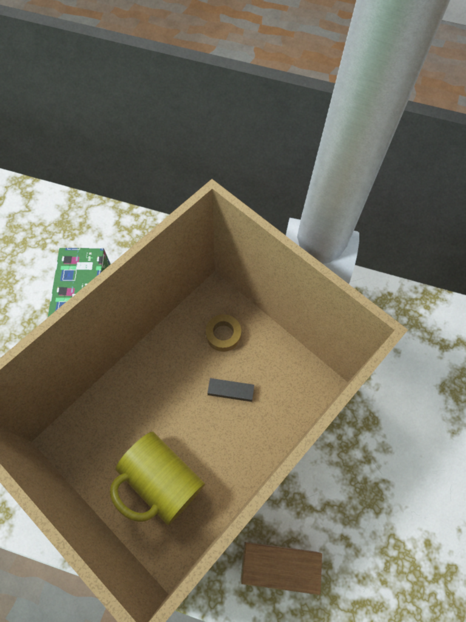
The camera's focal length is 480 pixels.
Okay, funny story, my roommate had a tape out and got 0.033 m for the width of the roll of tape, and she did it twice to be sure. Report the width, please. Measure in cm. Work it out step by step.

Physical size = 3.3 cm (your figure)
Answer: 3.3 cm
